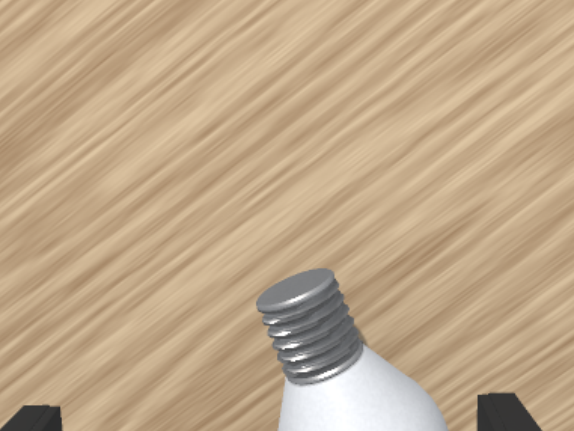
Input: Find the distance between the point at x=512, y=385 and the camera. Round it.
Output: Close to 6 inches.
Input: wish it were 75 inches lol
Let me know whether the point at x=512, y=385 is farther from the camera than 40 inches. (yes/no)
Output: no
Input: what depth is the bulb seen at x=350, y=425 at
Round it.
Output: Around 5 inches.
